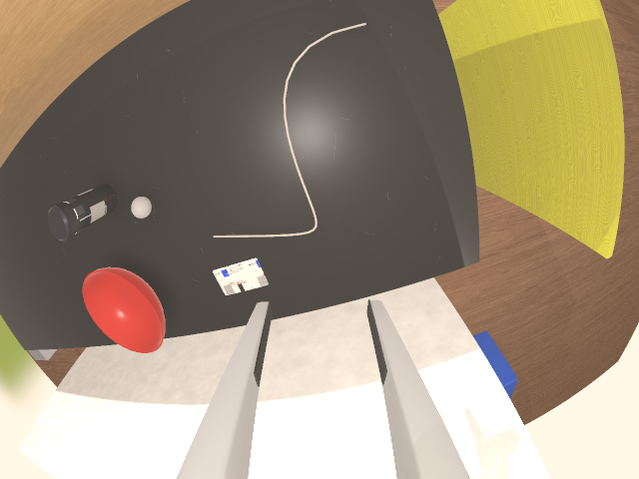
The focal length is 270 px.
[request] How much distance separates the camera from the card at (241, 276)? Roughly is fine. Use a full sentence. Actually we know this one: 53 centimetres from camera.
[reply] The scene depth at the card at (241, 276) is 53 centimetres.
